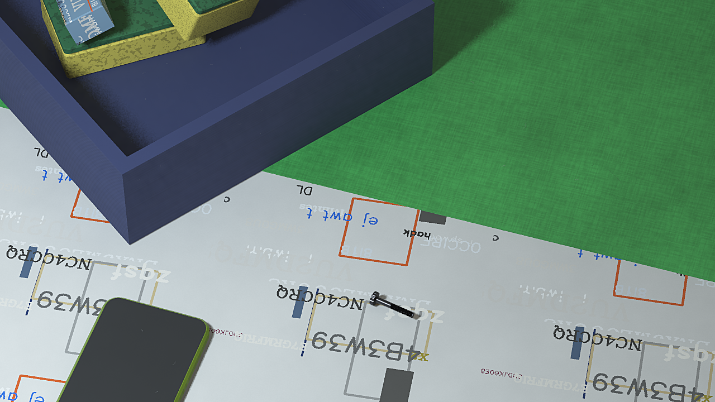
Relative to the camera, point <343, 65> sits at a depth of 1.93 metres.
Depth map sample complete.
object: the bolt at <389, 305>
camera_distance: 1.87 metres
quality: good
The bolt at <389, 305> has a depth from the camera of 1.87 metres.
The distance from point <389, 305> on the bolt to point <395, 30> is 0.2 metres.
